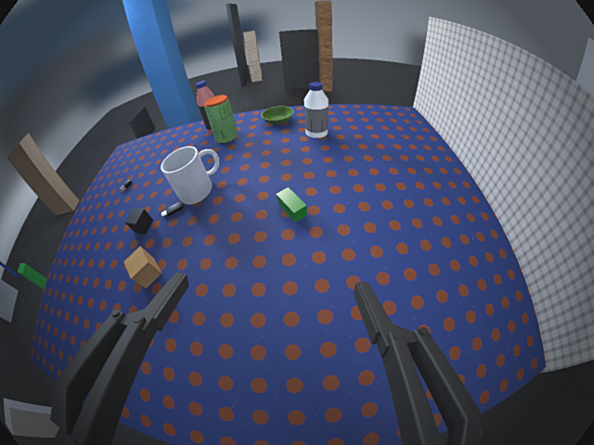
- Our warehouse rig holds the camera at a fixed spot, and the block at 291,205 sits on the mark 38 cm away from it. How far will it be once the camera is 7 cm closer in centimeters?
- 31 cm
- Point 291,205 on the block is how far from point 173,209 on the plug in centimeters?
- 25.9 cm
